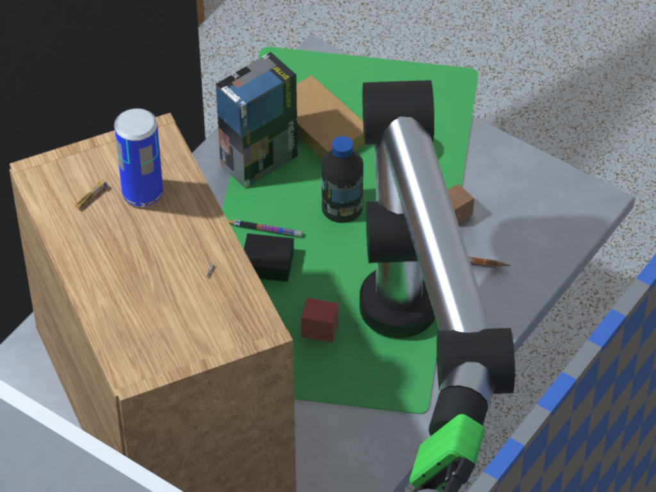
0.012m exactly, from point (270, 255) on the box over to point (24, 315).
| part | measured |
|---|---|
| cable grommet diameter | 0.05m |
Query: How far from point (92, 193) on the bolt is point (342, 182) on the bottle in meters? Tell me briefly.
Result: approx 0.47m
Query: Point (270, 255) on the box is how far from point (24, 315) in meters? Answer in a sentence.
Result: 0.012m can't be right. It looks like about 0.64m.
